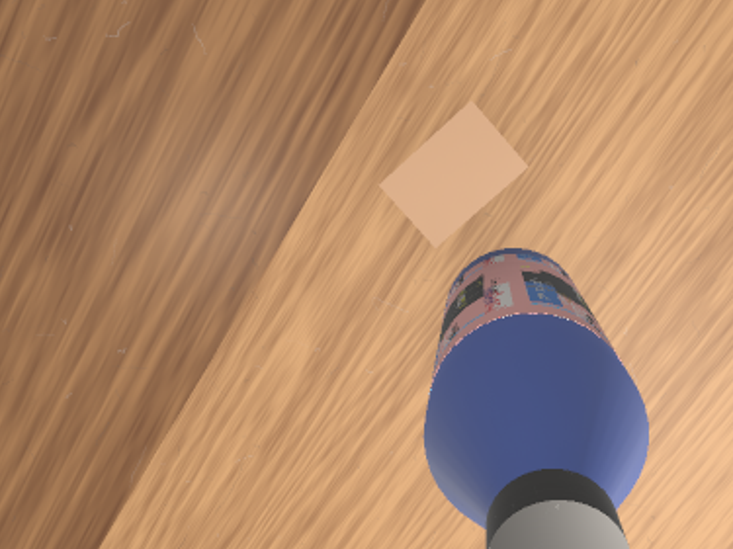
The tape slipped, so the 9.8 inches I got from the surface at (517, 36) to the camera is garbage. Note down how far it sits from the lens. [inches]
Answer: Roughly 11.6 inches.
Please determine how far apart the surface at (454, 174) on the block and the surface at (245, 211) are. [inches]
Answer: Roughly 4.4 inches.
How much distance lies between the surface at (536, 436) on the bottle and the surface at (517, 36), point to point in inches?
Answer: Roughly 7.9 inches.
